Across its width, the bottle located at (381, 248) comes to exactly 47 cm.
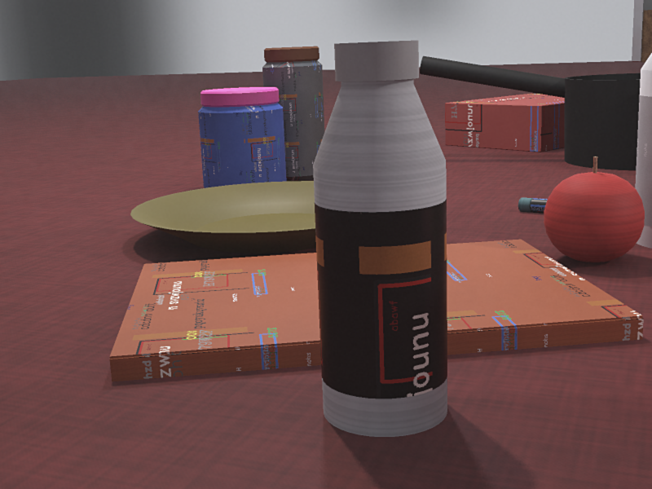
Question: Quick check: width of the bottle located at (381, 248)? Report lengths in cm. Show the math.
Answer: 47 cm can't be right, so I'll go by the picture.
Depth ≈ 30.6 cm
Endpoints: (316, 241), (446, 237)
Span in the image = sqrt((446 - 316)^2 + (241 - 237)^2) = 130 px
Focal length ≈ 840 px
True span = depth * span in the image / focal length = 30.6 * 130 / 840 = 4.7 cm
